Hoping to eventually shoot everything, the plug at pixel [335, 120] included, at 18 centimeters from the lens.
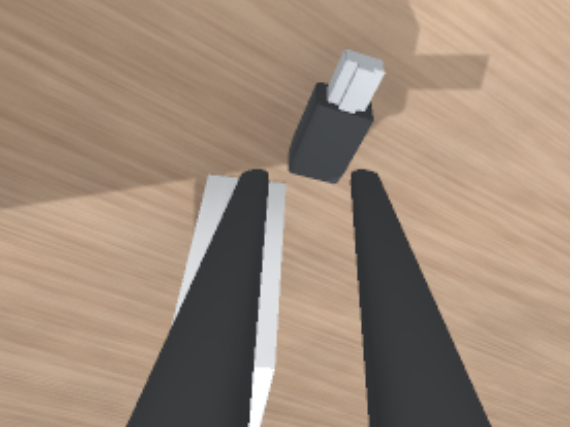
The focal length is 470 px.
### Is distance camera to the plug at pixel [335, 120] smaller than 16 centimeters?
Yes

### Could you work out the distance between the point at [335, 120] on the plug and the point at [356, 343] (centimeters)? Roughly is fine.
Around 16 centimeters

